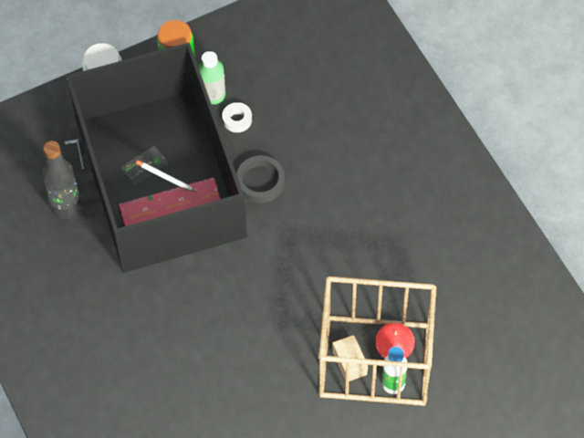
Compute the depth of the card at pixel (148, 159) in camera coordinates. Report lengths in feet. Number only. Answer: 12
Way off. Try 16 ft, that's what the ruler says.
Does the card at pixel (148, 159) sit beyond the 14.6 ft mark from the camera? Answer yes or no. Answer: Yes.
